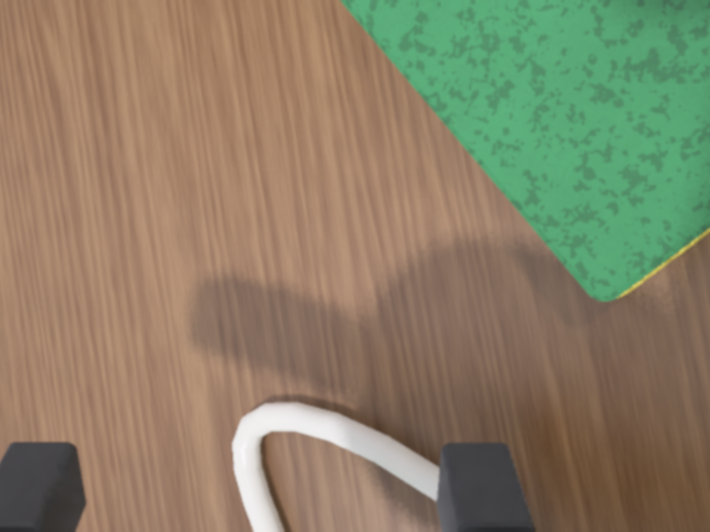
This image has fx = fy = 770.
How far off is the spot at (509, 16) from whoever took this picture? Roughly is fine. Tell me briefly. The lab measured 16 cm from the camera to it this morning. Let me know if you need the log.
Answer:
The depth of the spot at (509, 16) is 16 cm.
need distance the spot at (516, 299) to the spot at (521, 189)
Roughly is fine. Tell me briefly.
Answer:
The distance from the spot at (516, 299) to the spot at (521, 189) is 4 cm.
